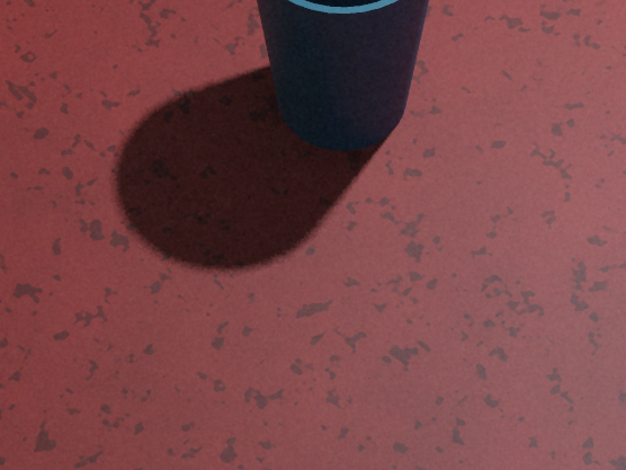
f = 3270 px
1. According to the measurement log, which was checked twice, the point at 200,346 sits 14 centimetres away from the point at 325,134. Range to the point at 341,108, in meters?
approximately 1.74m
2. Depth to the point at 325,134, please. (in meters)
approximately 1.77m
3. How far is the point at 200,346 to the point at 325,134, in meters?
0.14m
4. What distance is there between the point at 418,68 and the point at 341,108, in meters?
approximately 0.09m
